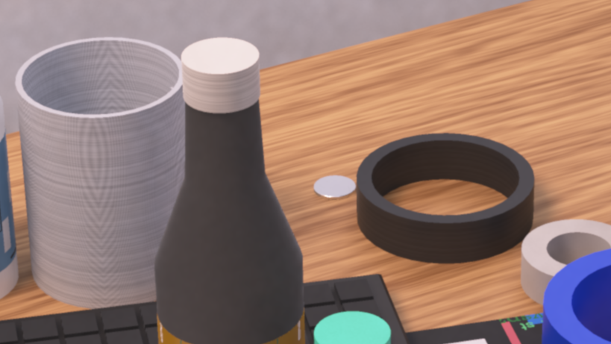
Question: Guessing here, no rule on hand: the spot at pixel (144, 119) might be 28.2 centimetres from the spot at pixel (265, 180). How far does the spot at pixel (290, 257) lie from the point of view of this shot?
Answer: around 101.9 centimetres

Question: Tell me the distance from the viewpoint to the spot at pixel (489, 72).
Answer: around 146 centimetres

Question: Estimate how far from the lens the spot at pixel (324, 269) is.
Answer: around 128.3 centimetres

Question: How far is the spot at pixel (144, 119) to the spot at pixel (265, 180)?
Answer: around 21 centimetres

